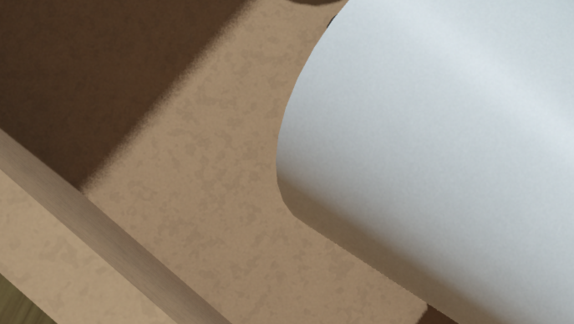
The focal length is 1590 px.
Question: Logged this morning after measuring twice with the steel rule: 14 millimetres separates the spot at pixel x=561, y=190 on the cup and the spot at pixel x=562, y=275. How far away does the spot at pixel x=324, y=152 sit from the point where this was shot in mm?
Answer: Approximately 288 millimetres.

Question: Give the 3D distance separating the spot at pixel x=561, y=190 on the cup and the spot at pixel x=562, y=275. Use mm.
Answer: 14 millimetres.

